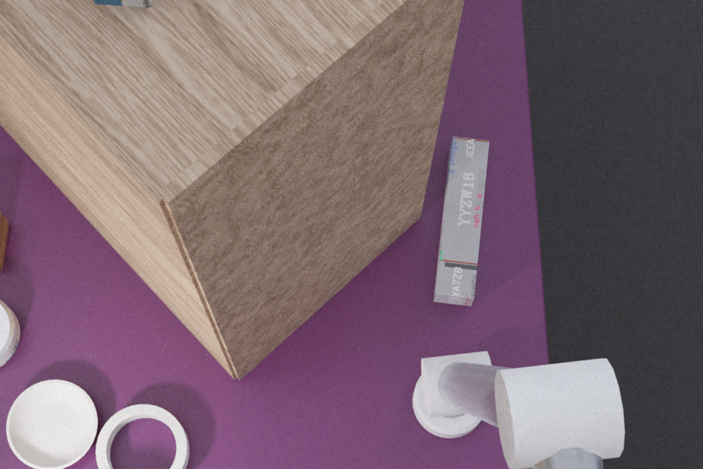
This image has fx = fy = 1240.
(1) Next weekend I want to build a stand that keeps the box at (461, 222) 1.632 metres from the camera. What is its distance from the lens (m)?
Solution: about 1.406 metres
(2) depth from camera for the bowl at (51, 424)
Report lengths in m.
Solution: about 1.367 metres
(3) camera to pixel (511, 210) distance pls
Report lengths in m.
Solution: about 1.451 metres
